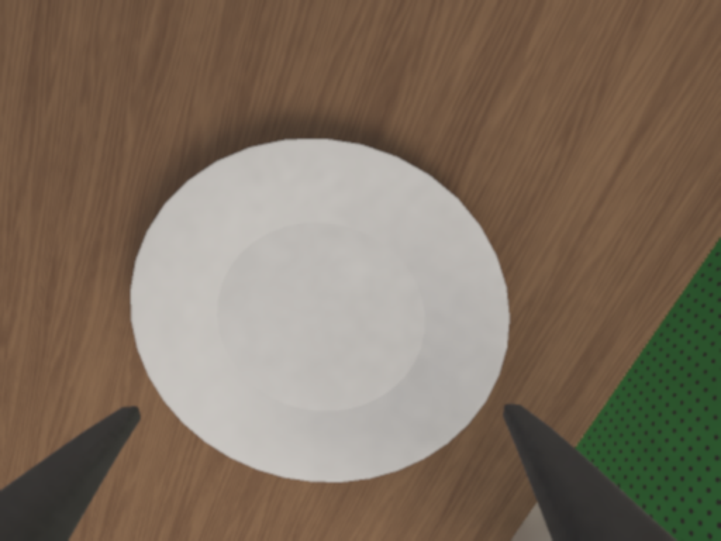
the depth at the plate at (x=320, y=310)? 347 millimetres
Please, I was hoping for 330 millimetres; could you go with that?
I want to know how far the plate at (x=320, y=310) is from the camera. 347 millimetres
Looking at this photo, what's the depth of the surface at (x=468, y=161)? 310 millimetres
